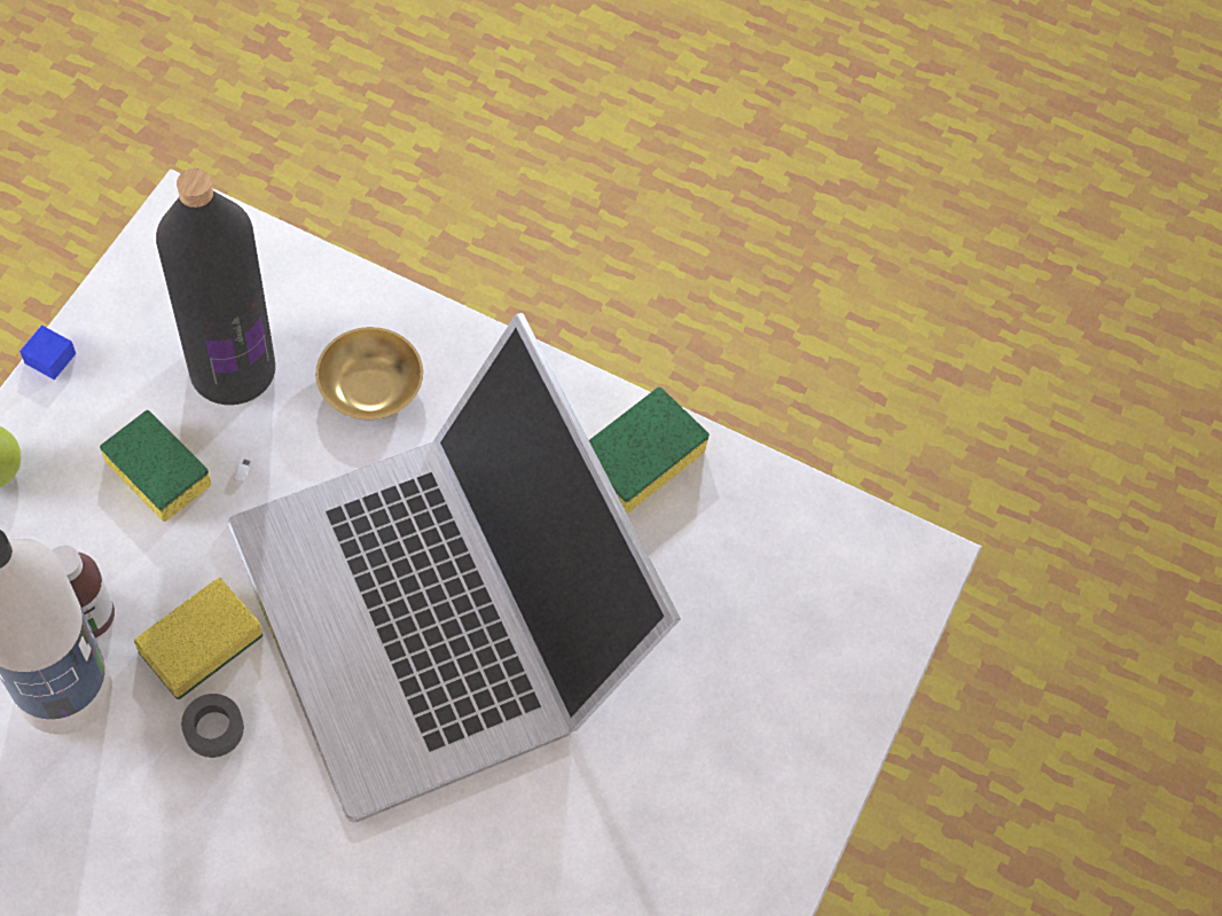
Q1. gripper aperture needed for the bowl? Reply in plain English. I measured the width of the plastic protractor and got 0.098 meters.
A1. Looks like 0.11 meters.

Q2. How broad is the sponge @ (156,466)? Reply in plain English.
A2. It measures about 0.07 meters.

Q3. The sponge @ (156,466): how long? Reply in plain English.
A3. It's 0.1 meters long.

